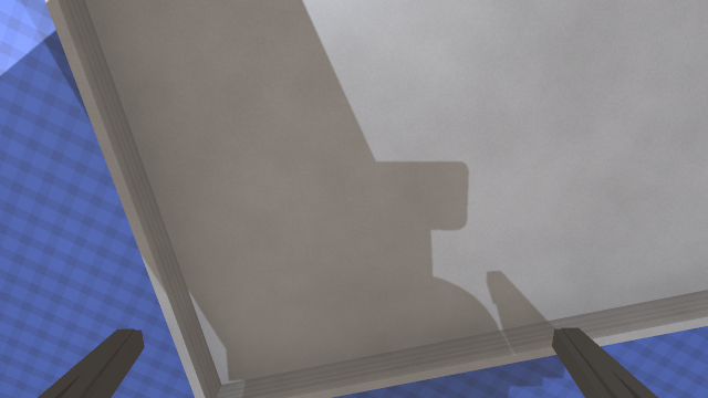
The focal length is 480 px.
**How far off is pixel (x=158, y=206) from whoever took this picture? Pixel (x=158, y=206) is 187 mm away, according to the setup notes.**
187 mm

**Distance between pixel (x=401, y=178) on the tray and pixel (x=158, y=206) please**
94 mm

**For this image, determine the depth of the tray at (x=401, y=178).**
184 mm

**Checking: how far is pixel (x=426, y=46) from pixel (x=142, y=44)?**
100 mm

